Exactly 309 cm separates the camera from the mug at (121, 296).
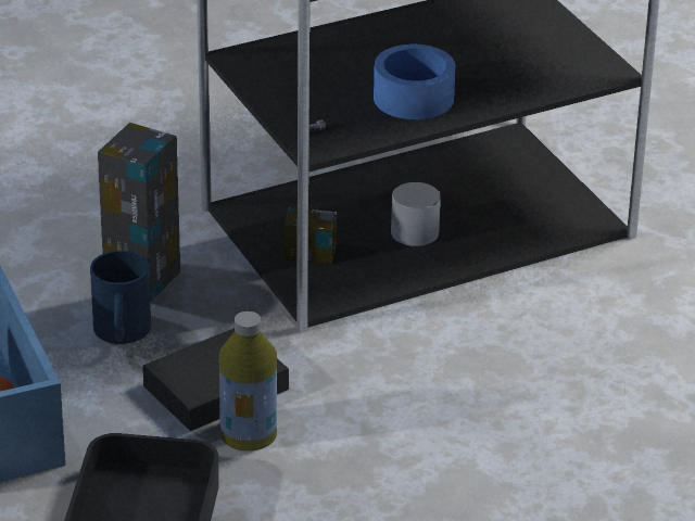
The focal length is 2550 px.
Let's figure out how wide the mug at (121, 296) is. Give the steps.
Depth: about 309.0 cm (as stated)
Endpoints: (91, 298), (148, 296)
Apparent size = sqrt((148 - 91)^2 + (298 - 296)^2) = 57 px
Actual size = depth * apparent size / focal length = 309.0 * 57 / 2550 = 6.9 cm
